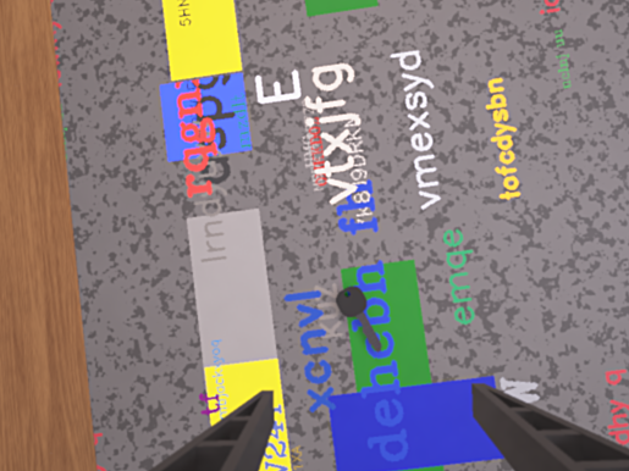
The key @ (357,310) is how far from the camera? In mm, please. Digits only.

293

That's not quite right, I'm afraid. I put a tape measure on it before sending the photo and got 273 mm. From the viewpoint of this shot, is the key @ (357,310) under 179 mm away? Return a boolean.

false

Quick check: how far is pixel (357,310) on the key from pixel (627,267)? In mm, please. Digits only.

169

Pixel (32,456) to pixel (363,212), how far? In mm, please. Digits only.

1105

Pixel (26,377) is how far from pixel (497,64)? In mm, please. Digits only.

1149

